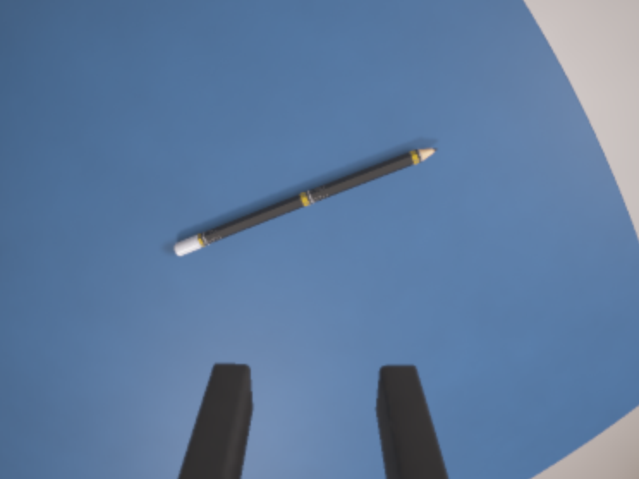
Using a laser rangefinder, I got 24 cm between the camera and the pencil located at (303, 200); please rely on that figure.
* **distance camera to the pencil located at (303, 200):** 24 cm
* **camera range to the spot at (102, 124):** 23 cm
